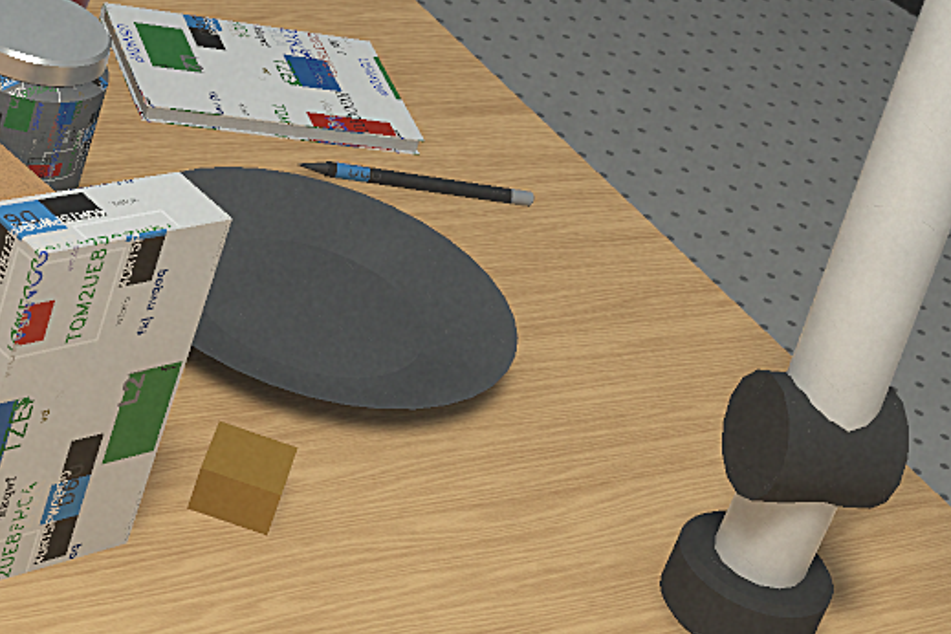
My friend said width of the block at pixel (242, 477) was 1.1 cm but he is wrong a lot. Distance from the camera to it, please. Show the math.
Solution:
Actual span ≈ 3.8 cm
Edge pixels: (202, 463), (281, 491)
Span in pixels = sqrt((281 - 202)^2 + (491 - 463)^2) = 84 px
Focal length ≈ 2740 px
Depth = focal length * actual span / span in pixels = 2740 * 3.8 / 84 = 124.0 cm
